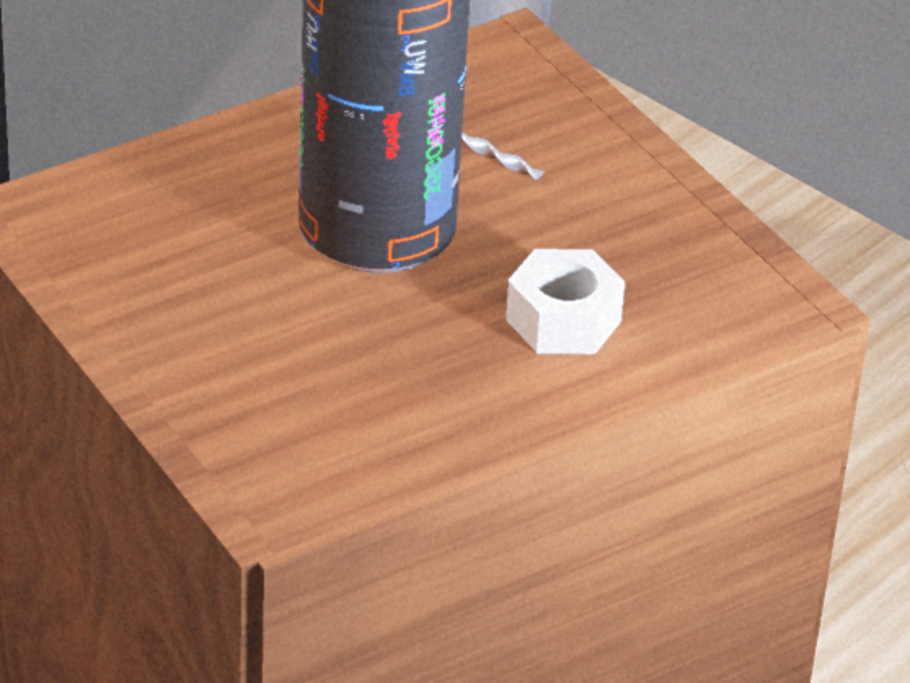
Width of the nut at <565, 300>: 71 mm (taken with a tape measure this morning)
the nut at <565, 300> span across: 71 mm
